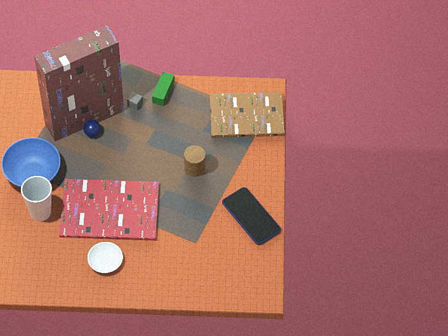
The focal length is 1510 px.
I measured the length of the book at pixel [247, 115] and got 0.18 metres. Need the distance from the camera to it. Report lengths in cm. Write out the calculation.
Physical size = 18.0 cm, as given
Edge pixels: (211, 115), (282, 113)
Size in pixels = sqrt((282 - 211)**2 + (115 - 113)**2) = 71 px
Distance = focal length * physical size / size in pixels = 1510 * 18.0 / 71 = 382.8 cm
